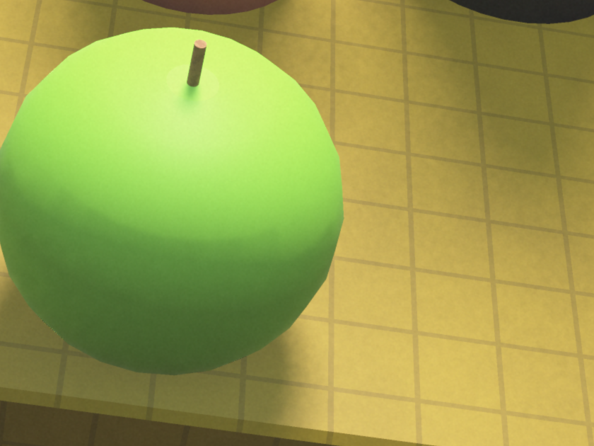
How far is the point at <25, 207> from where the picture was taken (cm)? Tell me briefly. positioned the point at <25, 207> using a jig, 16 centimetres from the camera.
16 cm.
